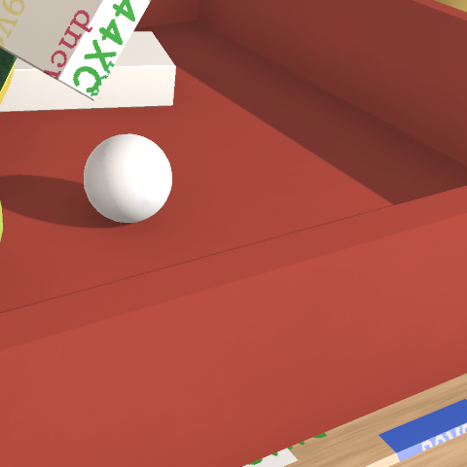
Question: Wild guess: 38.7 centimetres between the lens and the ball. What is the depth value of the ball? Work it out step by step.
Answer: Actual span ≈ 3.8 cm
Endpoints: (84, 178), (171, 178)
Span in the image = 171 − 84 = 87 px
Focal length ≈ 800 px
Distance = focal length × actual span ÷ span in the image = 800 × 3.8 ÷ 87 = 34.9 cm
